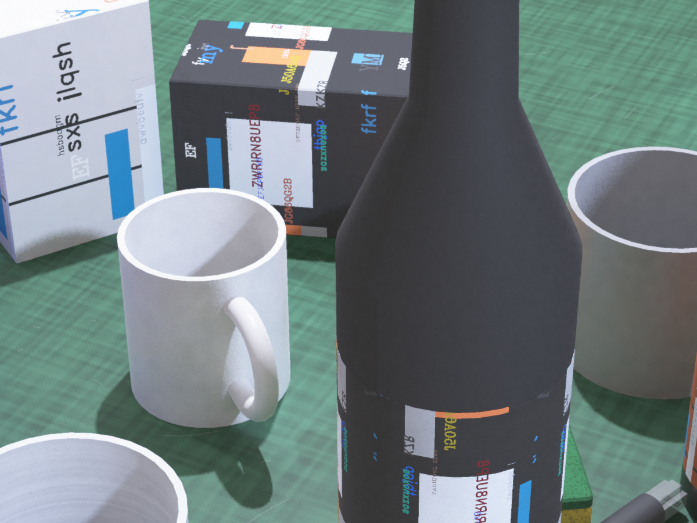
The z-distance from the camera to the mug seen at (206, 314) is 73.1 centimeters.
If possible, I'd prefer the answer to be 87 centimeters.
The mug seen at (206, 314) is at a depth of 73.1 centimeters.
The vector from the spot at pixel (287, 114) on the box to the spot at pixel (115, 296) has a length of 11.9 centimeters.
